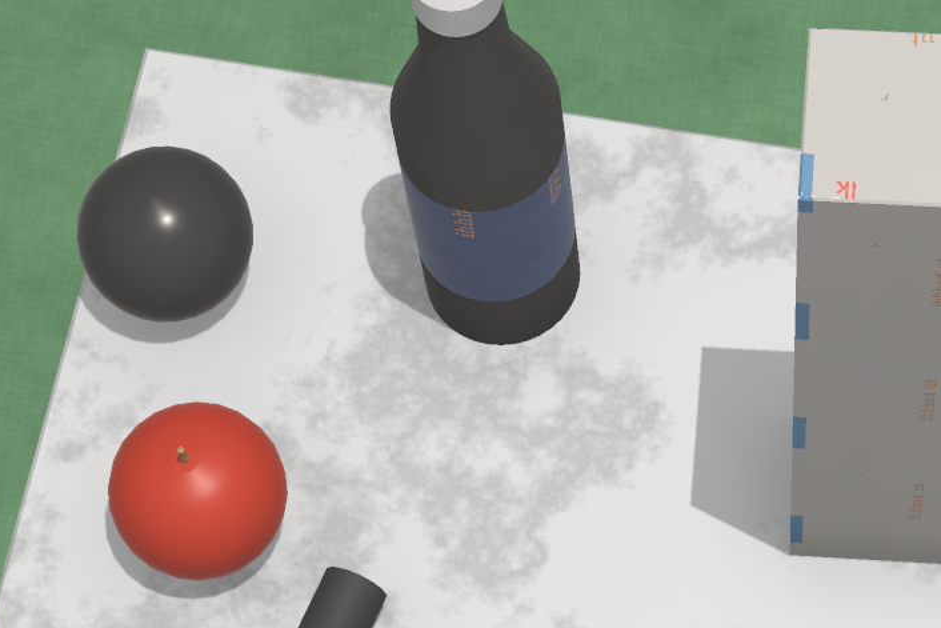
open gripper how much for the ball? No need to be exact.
approximately 0.07 metres
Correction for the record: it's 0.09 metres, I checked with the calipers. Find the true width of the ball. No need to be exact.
0.09 metres
